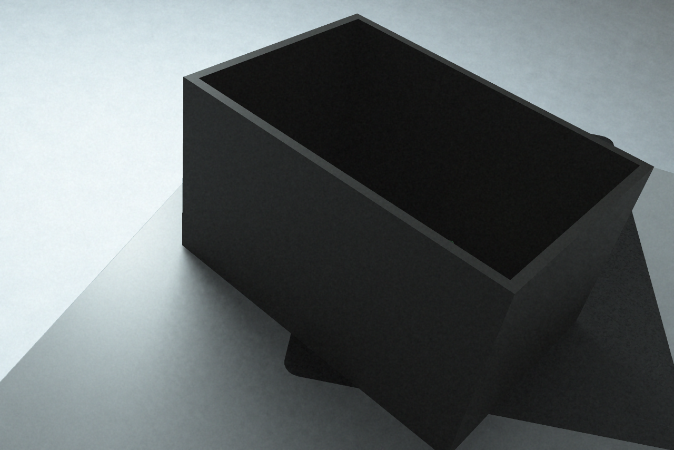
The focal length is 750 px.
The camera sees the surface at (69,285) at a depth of 1627 millimetres.
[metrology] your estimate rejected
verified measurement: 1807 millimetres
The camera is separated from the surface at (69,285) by 1807 millimetres.
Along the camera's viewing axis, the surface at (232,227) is 866 millimetres out.
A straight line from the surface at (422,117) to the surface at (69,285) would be 1160 millimetres long.
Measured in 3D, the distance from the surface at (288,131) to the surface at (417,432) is 422 millimetres.
